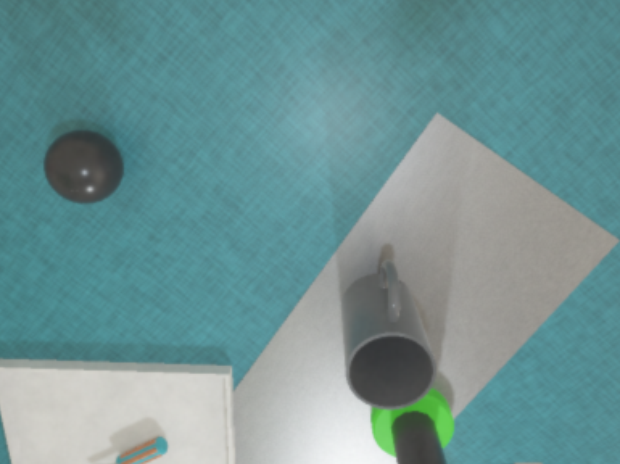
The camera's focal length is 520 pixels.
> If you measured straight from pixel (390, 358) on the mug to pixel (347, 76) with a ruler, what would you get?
27.2 centimeters
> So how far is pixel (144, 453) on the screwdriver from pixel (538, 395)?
44.4 centimeters
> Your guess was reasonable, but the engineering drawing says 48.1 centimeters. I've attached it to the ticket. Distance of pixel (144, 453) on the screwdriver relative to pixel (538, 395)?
48.1 centimeters
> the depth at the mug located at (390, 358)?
56 centimeters
